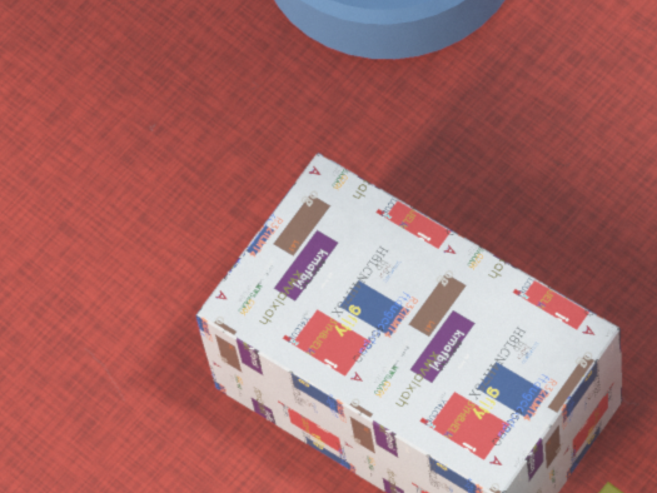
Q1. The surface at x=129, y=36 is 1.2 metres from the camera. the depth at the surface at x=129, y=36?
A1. 1.2 metres

